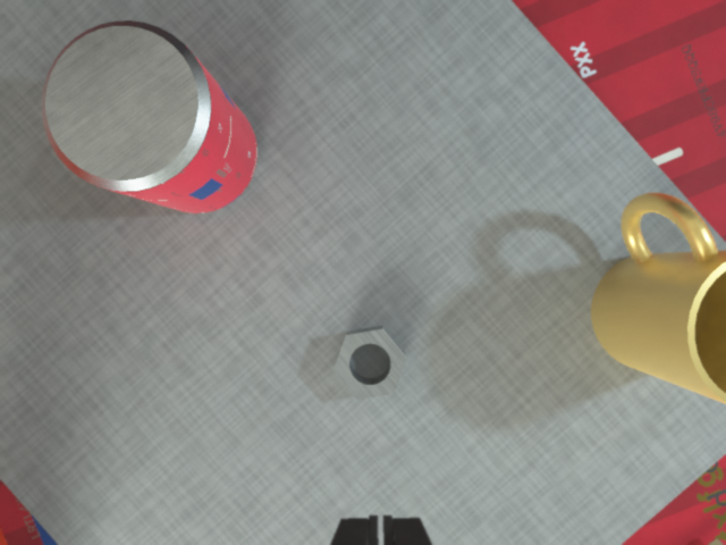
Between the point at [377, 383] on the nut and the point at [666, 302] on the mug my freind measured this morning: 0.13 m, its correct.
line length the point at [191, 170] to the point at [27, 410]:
0.174 m
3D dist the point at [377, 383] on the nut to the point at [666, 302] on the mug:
0.13 m
